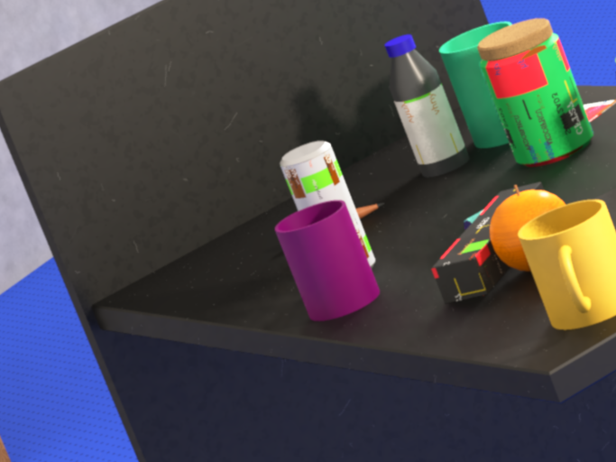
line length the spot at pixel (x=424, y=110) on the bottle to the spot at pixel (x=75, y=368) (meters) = 3.21
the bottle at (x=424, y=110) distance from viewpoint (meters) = 3.55
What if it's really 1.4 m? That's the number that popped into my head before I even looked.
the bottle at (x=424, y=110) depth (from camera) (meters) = 3.55
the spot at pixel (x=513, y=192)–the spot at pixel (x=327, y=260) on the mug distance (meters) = 0.2
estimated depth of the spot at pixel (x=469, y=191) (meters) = 3.46
